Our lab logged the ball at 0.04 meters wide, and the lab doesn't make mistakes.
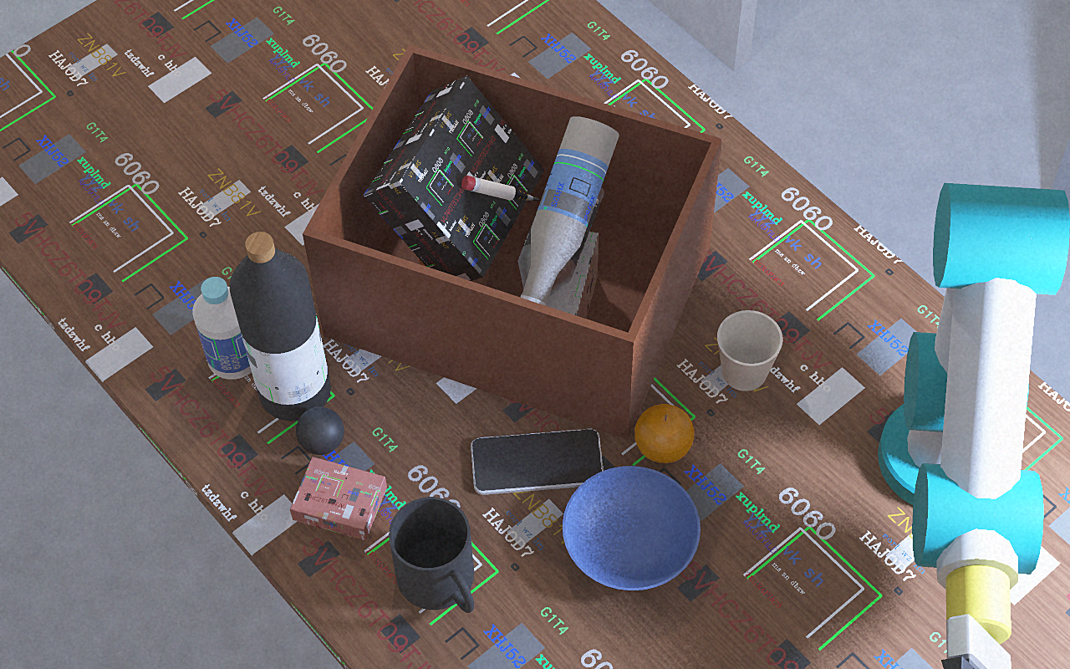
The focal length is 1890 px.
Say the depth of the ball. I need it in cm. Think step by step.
Real span = 4.0 cm (from the question)
Opposite edges: (303, 414), (336, 447)
Span in pixels = sqrt((336 - 303)^2 + (447 - 414)^2) = 47 px
Depth = focal length * real span / span in pixels = 1890 * 4.0 / 47 = 160.9 cm
